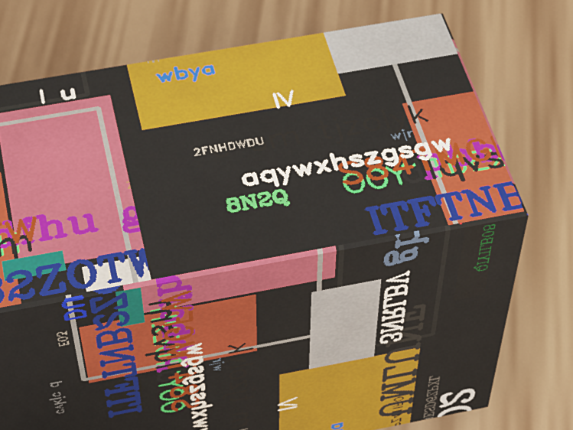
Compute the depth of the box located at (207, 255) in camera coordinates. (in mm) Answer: Around 320 millimeters
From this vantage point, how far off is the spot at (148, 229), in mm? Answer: Around 324 millimeters
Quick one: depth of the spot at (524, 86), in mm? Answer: Around 461 millimeters
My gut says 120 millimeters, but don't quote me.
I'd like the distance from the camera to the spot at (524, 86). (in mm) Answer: Around 461 millimeters
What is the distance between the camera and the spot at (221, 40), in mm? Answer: Around 472 millimeters
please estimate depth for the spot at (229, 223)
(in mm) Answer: Around 325 millimeters
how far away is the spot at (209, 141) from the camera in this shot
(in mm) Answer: Around 339 millimeters
